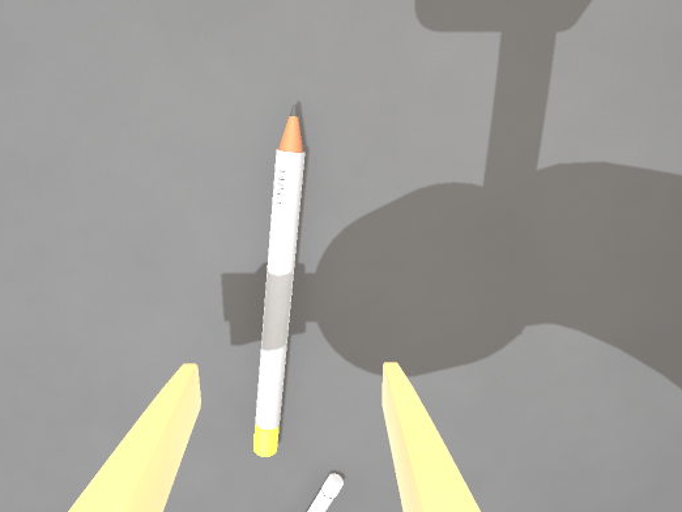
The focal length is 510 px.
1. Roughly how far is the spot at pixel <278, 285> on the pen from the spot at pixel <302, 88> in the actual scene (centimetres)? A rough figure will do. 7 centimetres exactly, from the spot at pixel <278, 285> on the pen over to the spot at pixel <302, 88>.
I get 7 centimetres.
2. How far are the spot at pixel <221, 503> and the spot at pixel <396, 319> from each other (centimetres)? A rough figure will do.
I get 12 centimetres.
